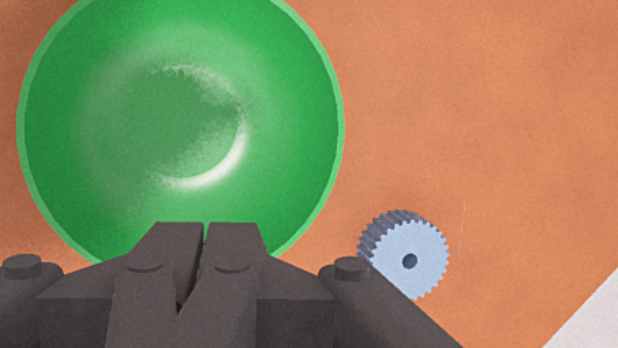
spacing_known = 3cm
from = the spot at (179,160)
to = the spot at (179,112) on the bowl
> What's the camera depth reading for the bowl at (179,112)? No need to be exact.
about 42cm
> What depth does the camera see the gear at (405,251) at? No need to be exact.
about 46cm
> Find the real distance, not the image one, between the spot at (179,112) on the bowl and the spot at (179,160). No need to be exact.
3cm
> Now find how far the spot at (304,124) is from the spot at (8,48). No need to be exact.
about 18cm
